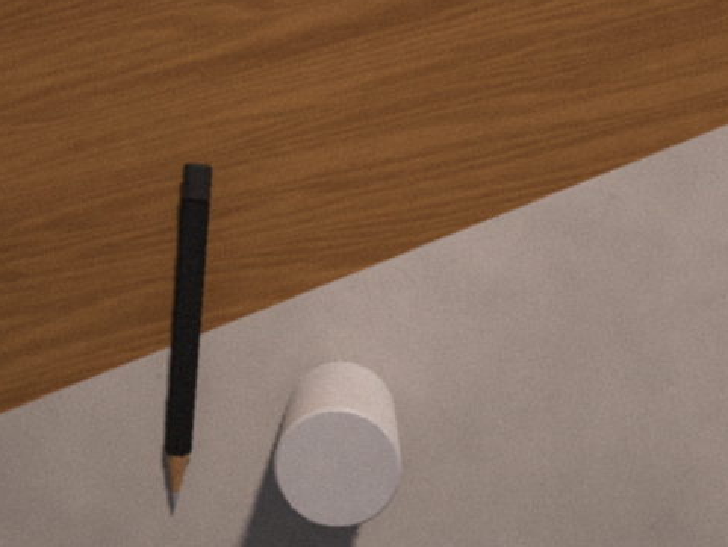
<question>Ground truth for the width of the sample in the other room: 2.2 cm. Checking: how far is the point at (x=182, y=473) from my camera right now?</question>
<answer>Close to 29.9 cm.</answer>
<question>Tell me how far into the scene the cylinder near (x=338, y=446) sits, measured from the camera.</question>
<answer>Maybe 25 cm.</answer>
